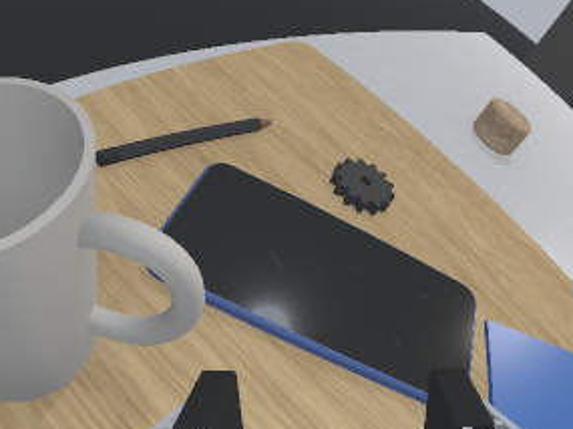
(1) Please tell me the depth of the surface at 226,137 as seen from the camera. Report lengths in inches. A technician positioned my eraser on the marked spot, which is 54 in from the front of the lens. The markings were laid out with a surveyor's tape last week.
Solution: ~10.4 in
